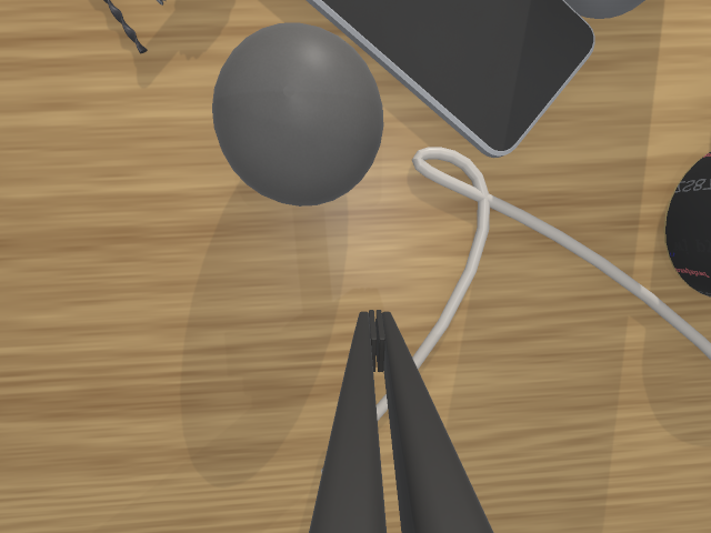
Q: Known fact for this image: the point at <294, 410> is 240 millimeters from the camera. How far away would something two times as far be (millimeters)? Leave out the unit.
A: 480
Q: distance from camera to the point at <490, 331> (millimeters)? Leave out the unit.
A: 239
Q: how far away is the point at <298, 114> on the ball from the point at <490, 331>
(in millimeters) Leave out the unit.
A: 188
